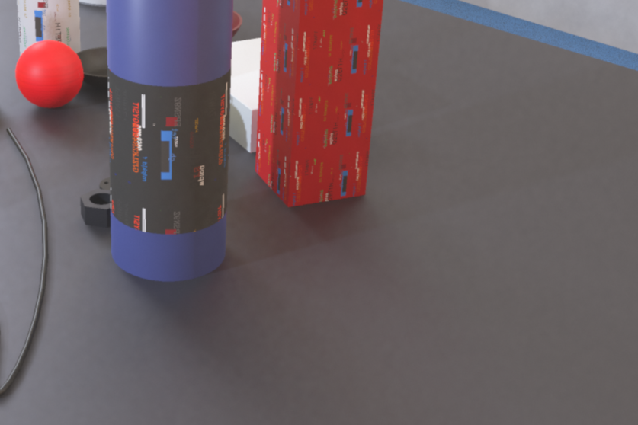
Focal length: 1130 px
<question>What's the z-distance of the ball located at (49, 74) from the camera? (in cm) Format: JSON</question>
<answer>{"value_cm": 107.9}</answer>
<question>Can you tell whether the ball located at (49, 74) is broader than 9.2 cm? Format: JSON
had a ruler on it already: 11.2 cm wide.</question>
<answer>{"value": true}</answer>
